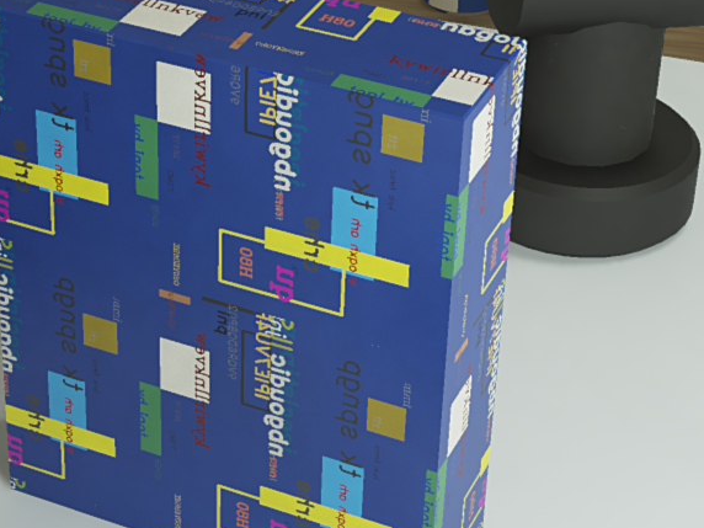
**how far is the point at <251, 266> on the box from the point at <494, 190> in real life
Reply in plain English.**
About 80 millimetres.

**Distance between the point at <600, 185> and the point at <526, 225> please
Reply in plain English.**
Looks like 36 millimetres.

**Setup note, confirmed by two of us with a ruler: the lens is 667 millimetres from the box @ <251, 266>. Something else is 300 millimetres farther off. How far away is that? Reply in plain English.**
Going by the figure you gave, it's 967 millimetres.

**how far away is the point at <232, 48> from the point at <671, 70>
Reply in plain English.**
I get 458 millimetres.

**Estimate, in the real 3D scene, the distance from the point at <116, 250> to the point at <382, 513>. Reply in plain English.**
Straight line: 123 millimetres.

